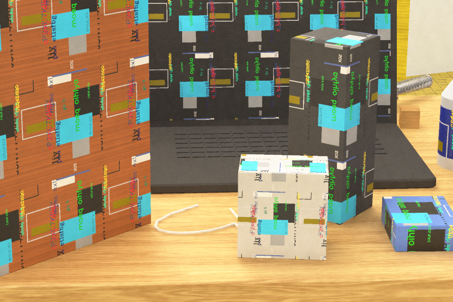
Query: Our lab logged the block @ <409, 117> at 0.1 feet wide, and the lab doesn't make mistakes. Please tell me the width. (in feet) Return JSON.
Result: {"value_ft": 0.1}
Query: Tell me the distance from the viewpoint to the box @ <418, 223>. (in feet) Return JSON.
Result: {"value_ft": 4.5}
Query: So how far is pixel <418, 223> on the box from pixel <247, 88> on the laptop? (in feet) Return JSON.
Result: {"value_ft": 1.6}
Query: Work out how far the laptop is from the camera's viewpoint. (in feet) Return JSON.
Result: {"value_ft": 5.8}
